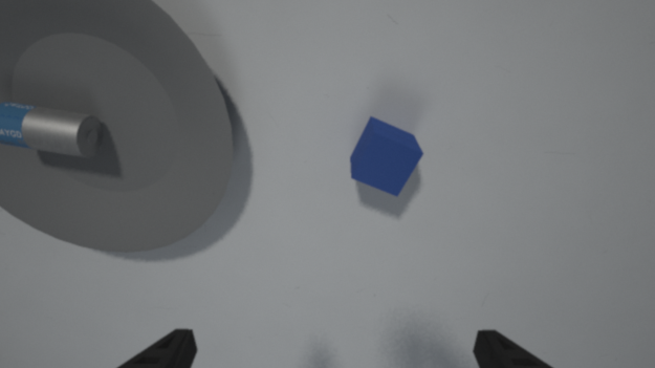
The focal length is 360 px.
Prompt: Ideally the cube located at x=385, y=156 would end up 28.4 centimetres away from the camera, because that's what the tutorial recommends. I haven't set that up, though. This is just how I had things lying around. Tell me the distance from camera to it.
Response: Roughly 20.4 centimetres

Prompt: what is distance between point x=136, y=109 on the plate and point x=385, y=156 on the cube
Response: Roughly 15.7 centimetres

